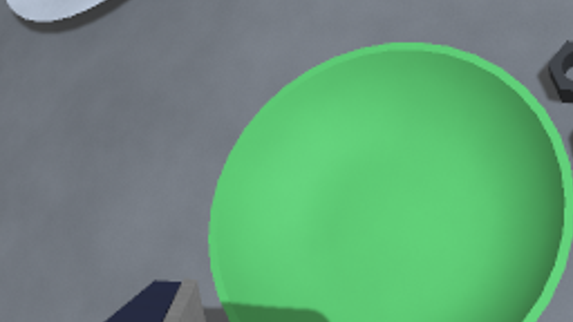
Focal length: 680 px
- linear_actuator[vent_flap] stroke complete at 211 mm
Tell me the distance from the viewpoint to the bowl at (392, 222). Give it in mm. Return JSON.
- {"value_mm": 224}
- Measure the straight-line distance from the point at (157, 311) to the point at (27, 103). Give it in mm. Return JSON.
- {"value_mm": 269}
